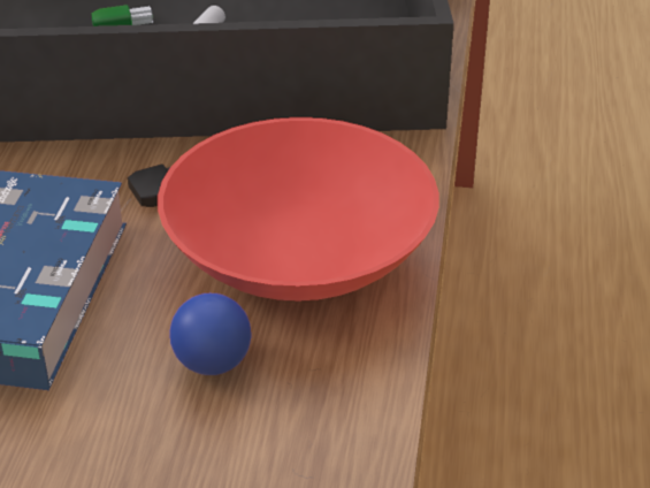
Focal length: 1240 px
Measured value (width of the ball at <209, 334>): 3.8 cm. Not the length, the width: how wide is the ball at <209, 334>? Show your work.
Real size = 3.8 cm (as stated)
So the width is 3.8 cm.
